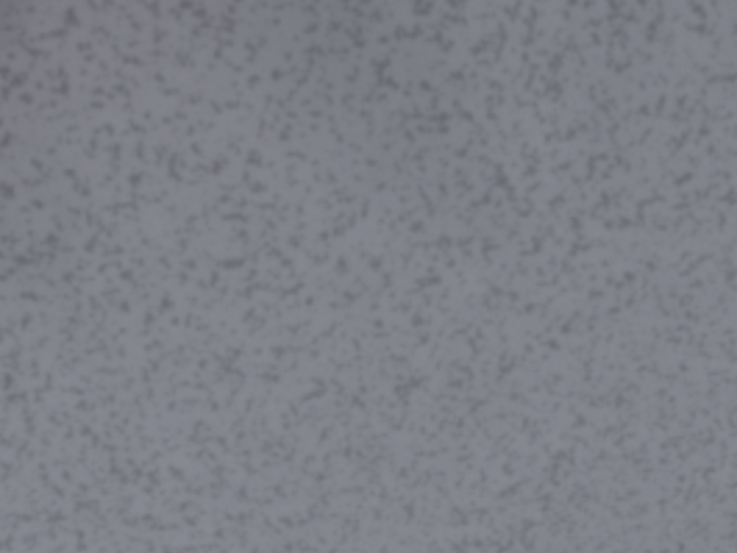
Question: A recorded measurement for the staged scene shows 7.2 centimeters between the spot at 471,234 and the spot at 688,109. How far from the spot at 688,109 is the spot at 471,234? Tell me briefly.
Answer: Between the spot at 471,234 and the spot at 688,109, the distance is 7.2 centimeters.

